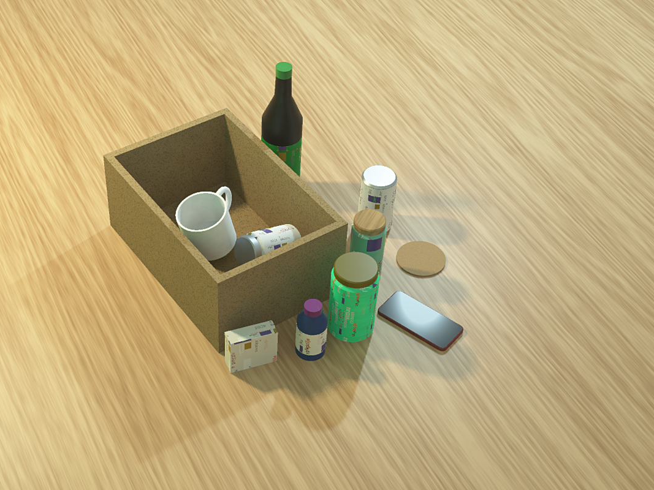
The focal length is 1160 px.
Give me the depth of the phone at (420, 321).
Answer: 2.02 m.
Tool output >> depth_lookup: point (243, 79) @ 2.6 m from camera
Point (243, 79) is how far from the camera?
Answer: 2.6 m.
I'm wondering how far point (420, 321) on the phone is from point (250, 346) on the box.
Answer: 0.33 m.
